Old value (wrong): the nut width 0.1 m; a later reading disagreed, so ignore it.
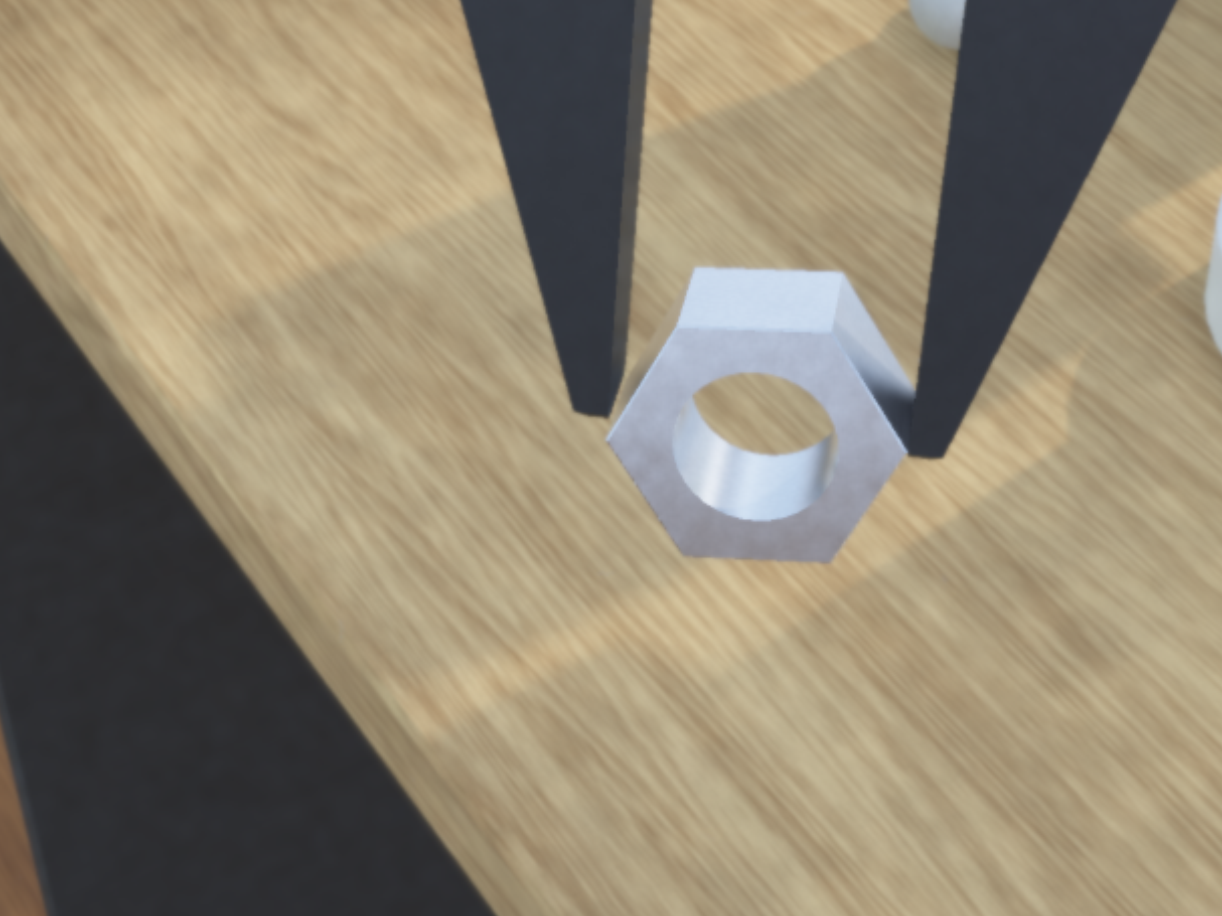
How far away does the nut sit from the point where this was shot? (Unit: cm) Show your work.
Real span ~ 3.6 cm
Opposite edges: (616, 407), (909, 421)
Apparent span = sqrt((909 - 616)**2 + (421 - 407)**2) = 293 px
Focal length ~ 2690 px
Depth = focal length * real span / apparent span = 2690 * 3.6 / 293 = 33.1 cm
